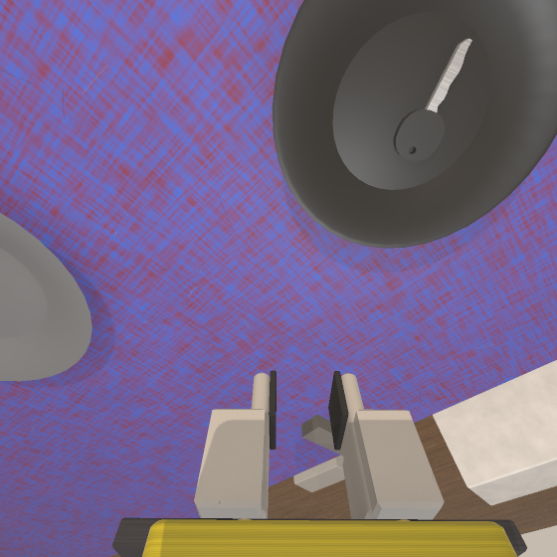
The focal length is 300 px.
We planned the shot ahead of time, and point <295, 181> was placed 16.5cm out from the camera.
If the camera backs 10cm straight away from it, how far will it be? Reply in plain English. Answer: Going by the figure you gave, it's 26.5cm.
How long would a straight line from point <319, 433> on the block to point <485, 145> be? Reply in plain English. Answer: It comes to 28.3cm.
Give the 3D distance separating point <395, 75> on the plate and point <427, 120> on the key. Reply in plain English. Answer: I get 2.8cm.
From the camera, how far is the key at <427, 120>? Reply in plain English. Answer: 15.9cm.
